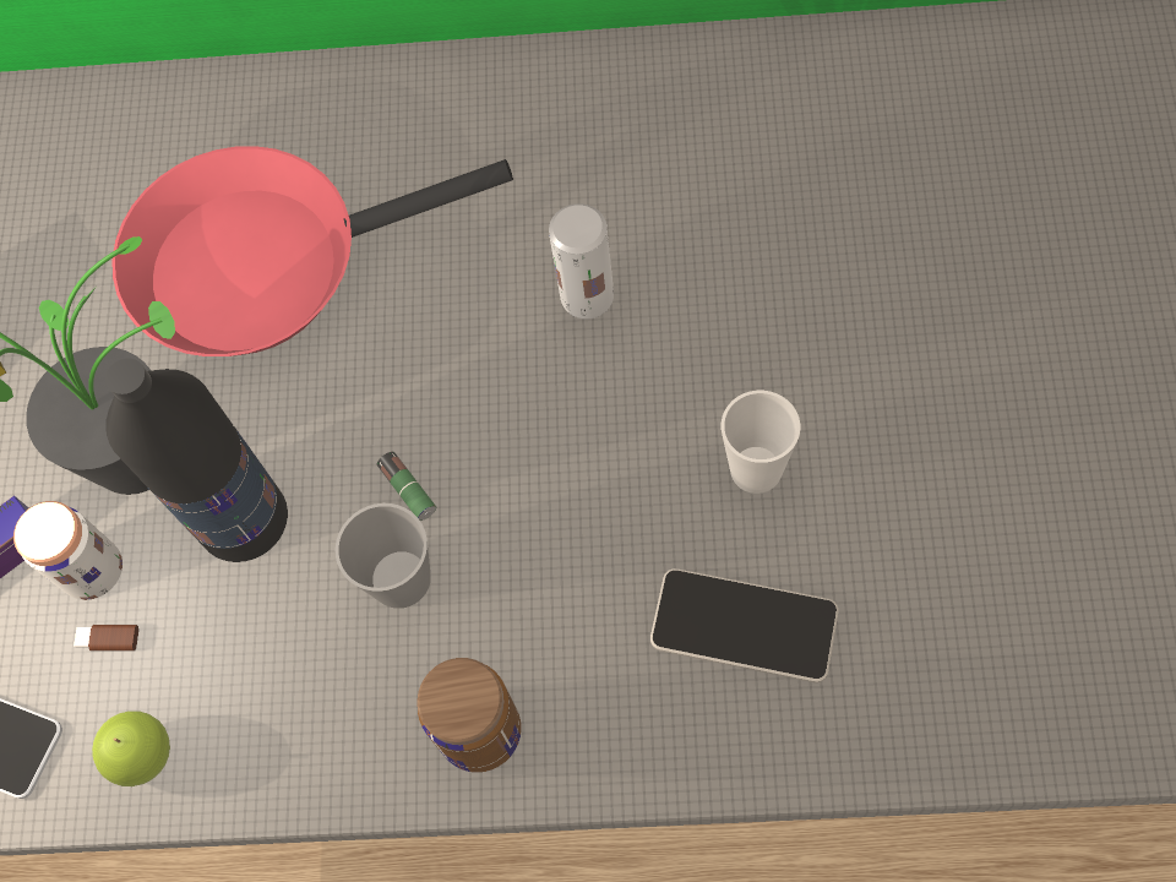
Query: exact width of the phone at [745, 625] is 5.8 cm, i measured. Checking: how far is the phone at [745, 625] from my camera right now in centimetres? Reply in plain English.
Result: The phone at [745, 625] is at a depth of 101cm.
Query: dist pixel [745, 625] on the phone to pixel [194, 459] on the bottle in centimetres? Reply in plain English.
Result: In the real scene, pixel [745, 625] on the phone and pixel [194, 459] on the bottle are separated by 38.2cm, point to point.
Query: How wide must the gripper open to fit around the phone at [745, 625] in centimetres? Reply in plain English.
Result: Width-wise, the phone at [745, 625] comes in at 5.8cm.
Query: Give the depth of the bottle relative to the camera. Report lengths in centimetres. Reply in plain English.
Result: Along the camera's viewing axis, the bottle is 90.4cm out.
